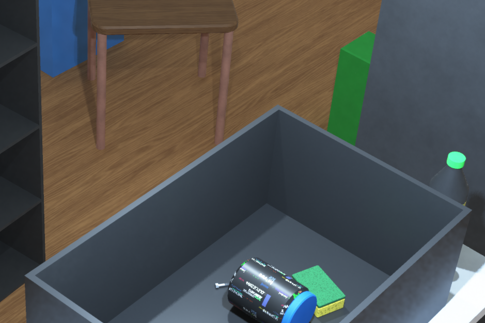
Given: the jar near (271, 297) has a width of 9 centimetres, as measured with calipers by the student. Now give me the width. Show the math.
Physical size ≈ 9.0 cm, as given
No estimate is needed, so the answer is 9.0 cm.
